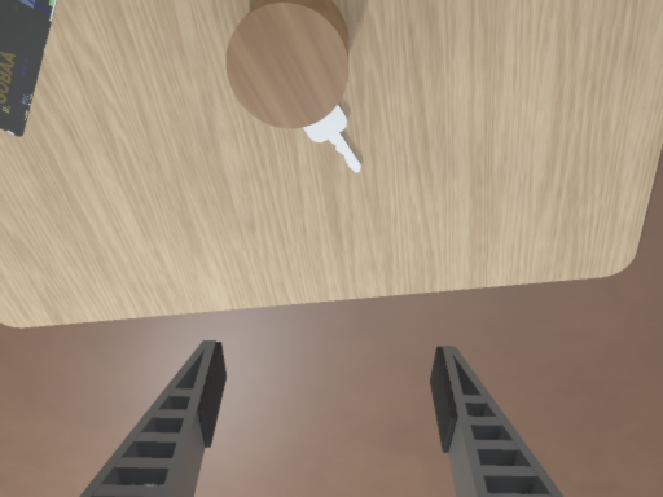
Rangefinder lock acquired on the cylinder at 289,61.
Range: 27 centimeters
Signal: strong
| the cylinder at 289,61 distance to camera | 27 centimeters. |
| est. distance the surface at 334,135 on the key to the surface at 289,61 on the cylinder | 9 centimeters. |
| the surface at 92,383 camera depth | 52 centimeters. |
